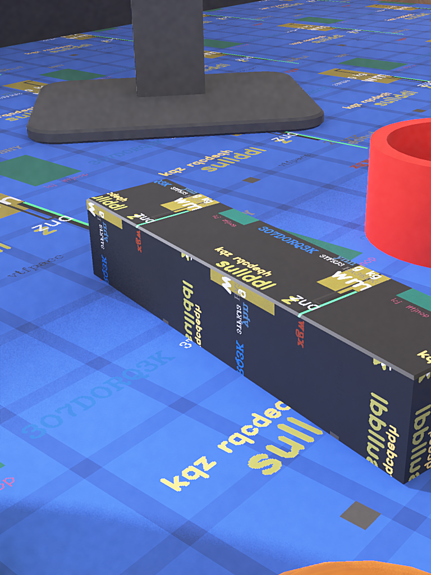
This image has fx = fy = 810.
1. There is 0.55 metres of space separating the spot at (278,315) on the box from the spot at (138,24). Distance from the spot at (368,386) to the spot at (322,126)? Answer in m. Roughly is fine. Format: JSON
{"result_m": 0.5}
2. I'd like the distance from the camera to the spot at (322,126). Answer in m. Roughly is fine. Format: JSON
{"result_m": 0.77}
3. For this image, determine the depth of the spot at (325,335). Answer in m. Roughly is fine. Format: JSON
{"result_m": 0.32}
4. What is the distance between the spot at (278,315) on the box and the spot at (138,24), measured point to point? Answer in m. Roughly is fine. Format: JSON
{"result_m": 0.55}
